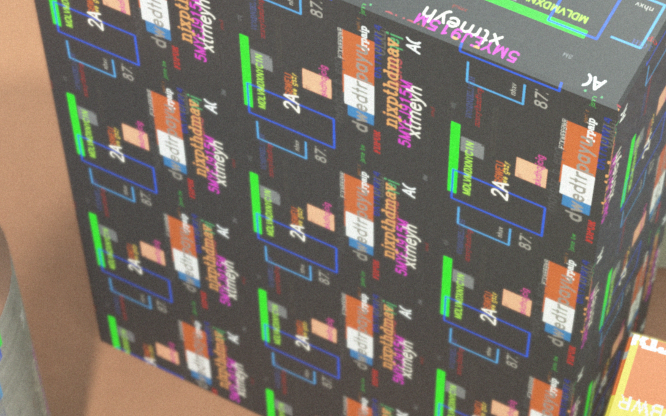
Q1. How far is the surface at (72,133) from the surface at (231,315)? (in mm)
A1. 70 mm

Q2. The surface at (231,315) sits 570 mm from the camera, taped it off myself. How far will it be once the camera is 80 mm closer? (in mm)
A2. 490 mm

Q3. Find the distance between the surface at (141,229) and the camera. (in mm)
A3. 558 mm

